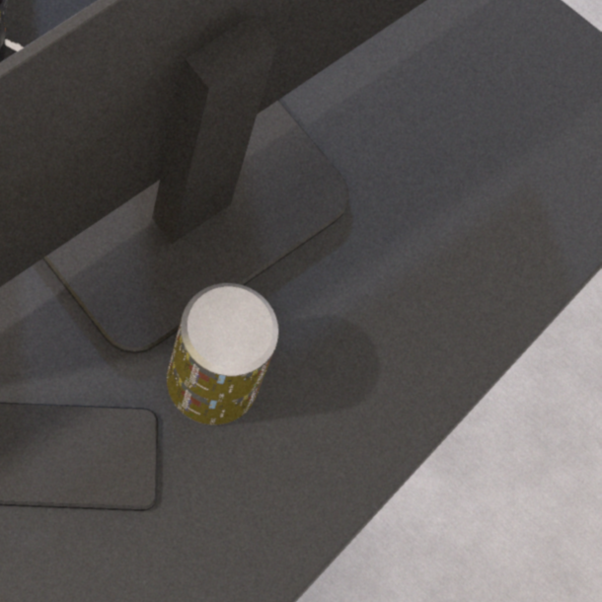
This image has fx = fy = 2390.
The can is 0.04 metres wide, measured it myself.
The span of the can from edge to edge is 0.04 metres.
